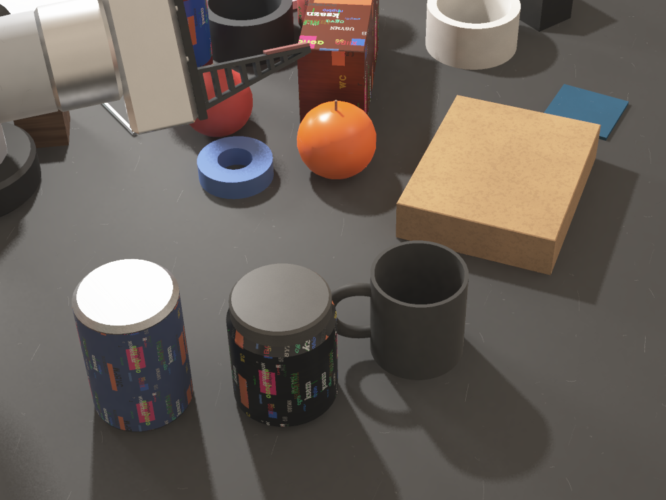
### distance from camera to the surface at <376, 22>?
approx. 1.214 m

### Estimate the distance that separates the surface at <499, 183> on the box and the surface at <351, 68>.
approx. 0.177 m

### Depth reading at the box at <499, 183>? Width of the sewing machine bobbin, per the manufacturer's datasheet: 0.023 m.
approx. 1.027 m

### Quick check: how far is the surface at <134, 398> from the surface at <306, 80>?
approx. 0.382 m

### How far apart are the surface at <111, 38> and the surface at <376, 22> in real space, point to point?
approx. 0.465 m

